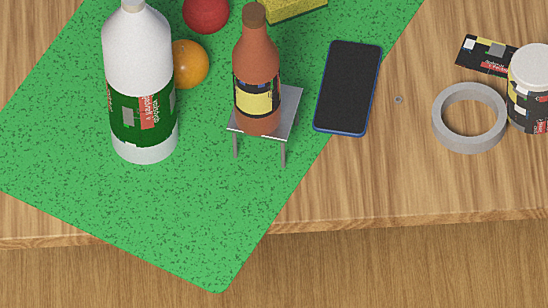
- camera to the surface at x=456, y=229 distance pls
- 5.45m
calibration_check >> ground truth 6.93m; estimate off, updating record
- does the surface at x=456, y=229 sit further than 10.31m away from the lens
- no
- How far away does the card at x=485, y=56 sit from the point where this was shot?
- 6.09m
